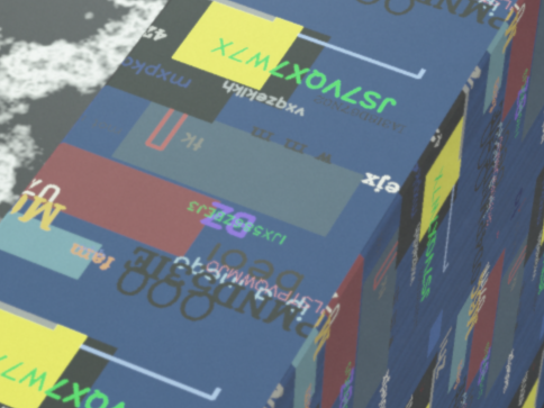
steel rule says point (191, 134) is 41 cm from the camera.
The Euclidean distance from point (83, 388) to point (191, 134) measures 5 cm.
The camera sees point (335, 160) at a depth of 41 cm.
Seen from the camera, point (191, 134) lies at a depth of 41 cm.
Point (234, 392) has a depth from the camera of 38 cm.
